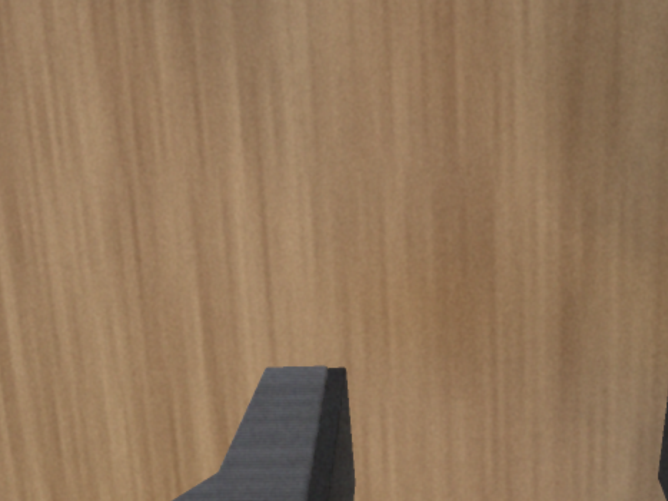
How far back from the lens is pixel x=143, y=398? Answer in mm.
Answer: It's about 151 millimeters away.
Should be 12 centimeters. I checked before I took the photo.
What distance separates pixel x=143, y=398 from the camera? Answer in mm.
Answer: It's 120 millimeters away.
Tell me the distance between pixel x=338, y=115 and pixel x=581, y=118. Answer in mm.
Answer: Straight line: 30 millimeters.
